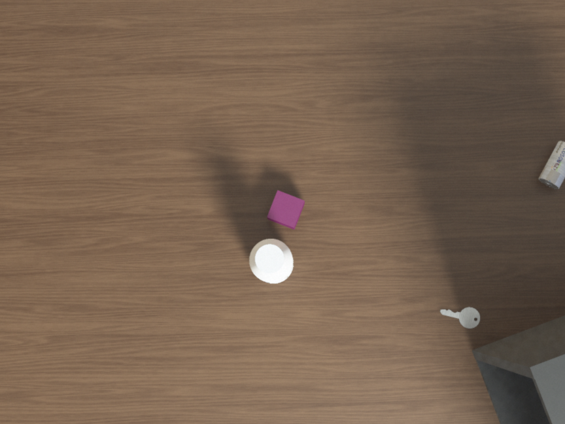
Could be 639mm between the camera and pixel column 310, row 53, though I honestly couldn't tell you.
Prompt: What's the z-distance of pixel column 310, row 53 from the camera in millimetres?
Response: 1214

